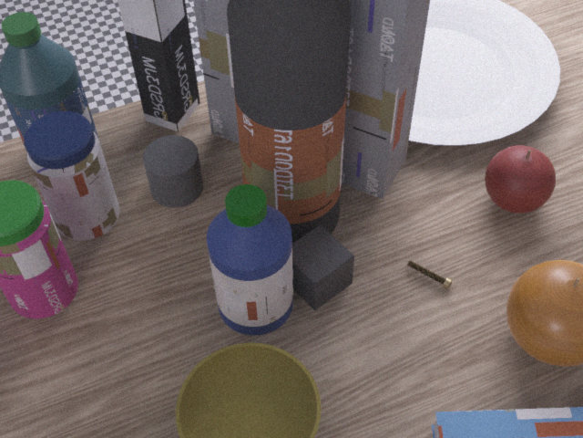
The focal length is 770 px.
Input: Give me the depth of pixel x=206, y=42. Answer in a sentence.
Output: It's roughly 69.5 cm from the lens.
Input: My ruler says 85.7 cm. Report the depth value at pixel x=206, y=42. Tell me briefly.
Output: 85.7 cm from the camera.
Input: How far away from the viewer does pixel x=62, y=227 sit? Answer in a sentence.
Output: The depth is 85.8 cm.
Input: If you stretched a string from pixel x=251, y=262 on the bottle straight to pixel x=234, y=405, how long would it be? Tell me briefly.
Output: 15 cm
